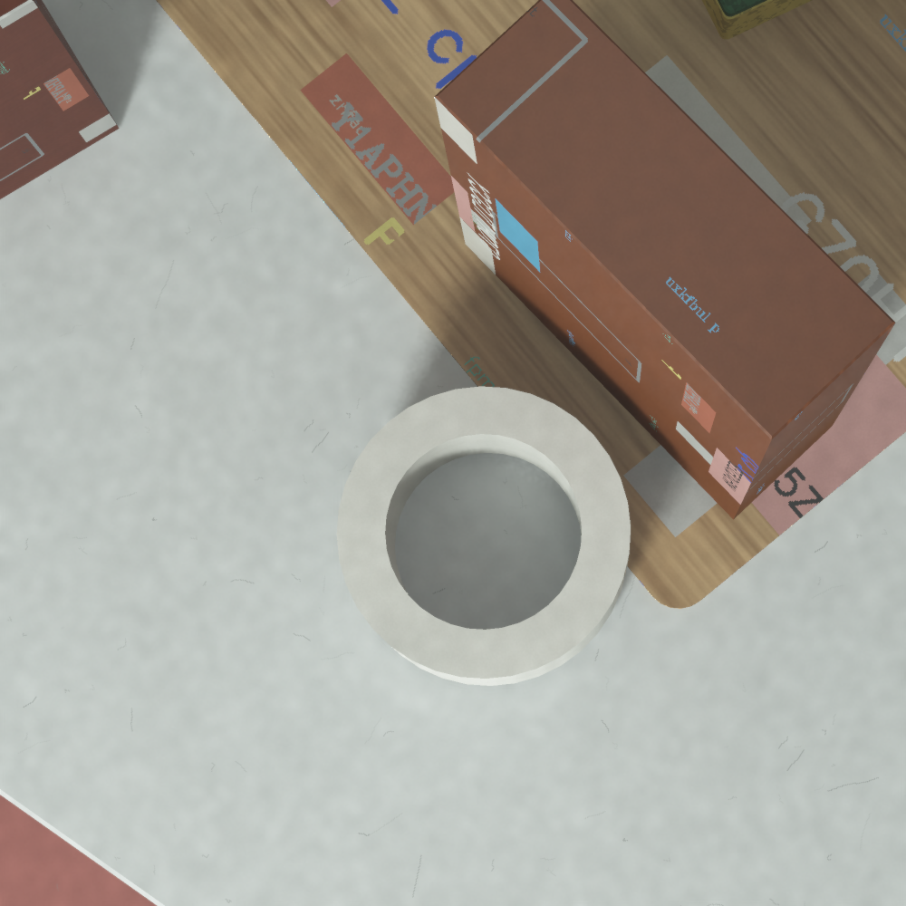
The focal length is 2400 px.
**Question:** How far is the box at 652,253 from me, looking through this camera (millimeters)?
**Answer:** 779 millimeters

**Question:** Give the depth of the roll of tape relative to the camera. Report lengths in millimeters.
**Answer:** 933 millimeters

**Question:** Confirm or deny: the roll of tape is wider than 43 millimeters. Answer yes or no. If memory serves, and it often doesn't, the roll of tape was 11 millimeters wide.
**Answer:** Yes

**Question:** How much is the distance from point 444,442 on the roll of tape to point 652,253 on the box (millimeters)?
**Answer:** 179 millimeters

